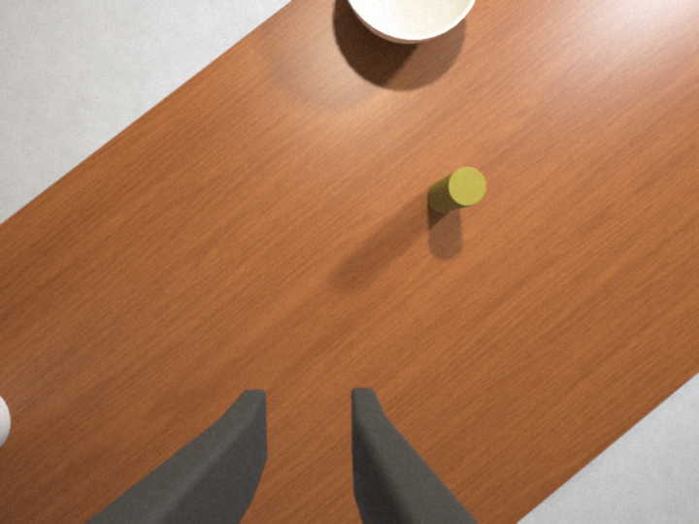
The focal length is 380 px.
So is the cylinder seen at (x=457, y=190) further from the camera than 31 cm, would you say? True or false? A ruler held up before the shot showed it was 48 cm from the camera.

true

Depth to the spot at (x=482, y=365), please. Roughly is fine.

60 cm

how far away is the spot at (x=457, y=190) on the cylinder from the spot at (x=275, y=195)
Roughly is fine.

26 cm

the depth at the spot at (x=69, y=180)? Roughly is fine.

54 cm

